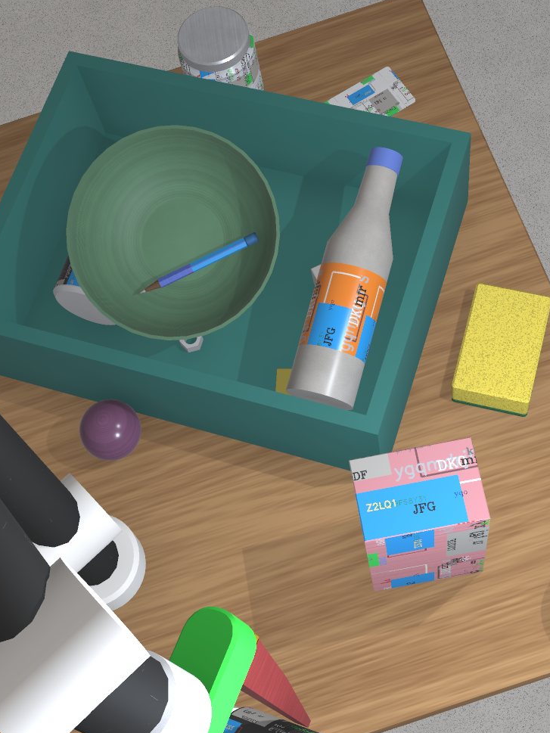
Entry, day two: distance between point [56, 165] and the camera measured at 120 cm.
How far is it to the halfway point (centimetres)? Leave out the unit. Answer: 60
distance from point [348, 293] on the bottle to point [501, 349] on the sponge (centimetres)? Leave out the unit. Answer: 16
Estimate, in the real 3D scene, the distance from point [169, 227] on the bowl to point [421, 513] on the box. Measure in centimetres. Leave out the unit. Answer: 39.1
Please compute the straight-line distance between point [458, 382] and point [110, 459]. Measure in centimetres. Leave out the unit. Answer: 31.8
